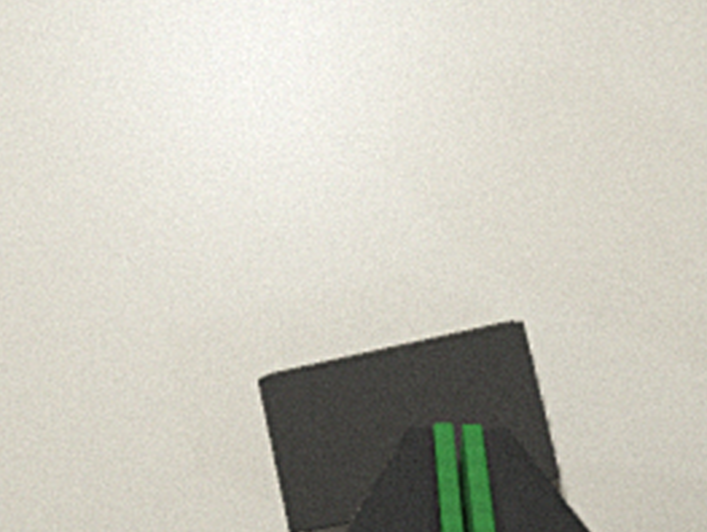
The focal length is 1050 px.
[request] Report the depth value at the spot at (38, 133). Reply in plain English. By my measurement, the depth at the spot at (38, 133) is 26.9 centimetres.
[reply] The answer is 26.9 centimetres.
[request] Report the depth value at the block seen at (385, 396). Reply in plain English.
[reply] 23.9 centimetres.
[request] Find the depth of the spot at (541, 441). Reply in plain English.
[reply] The camera is 23.7 centimetres from the spot at (541, 441).
